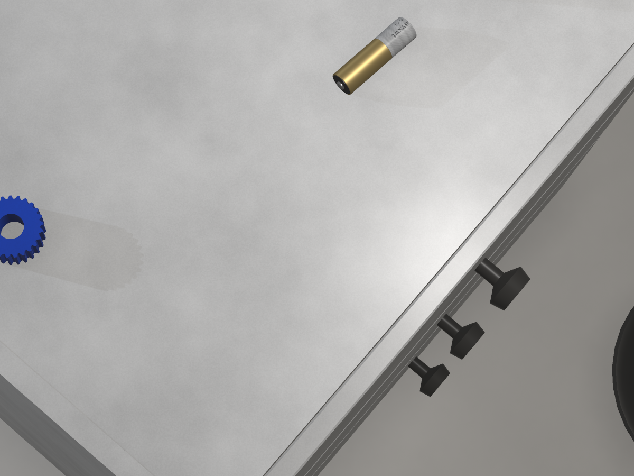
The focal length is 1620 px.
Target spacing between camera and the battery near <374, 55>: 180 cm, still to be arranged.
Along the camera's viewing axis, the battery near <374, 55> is 86.9 cm out.
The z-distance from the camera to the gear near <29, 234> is 82.9 cm.
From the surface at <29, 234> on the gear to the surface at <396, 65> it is 21.8 cm.
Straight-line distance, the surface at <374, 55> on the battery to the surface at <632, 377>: 54.5 cm.
